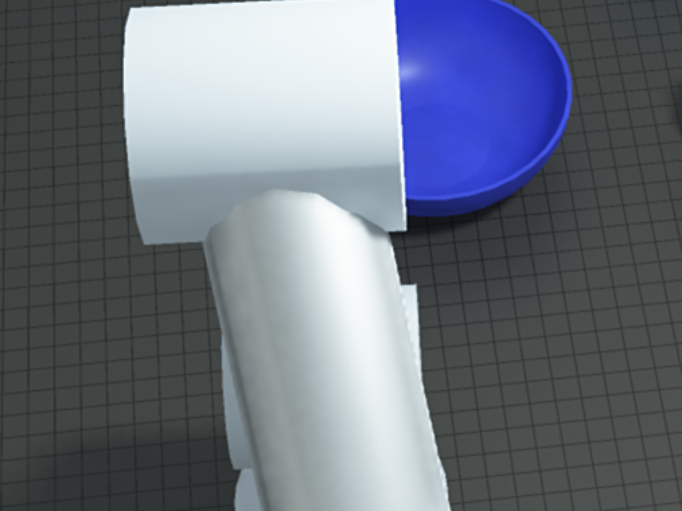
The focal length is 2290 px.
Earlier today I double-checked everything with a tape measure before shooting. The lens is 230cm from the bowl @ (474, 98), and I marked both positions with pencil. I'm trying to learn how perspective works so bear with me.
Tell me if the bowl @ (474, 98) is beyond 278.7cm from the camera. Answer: no
